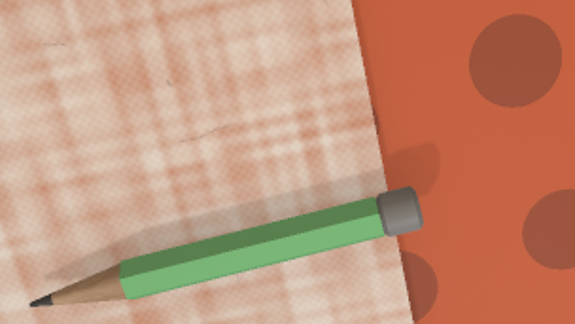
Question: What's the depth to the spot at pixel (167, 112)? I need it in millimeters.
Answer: 163 millimeters.

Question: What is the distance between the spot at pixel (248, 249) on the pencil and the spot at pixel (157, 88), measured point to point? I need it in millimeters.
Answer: 39 millimeters.

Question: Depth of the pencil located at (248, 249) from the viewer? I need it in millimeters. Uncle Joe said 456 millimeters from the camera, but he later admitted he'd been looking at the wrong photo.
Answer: 163 millimeters.

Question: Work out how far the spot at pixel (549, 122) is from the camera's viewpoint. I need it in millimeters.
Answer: 164 millimeters.

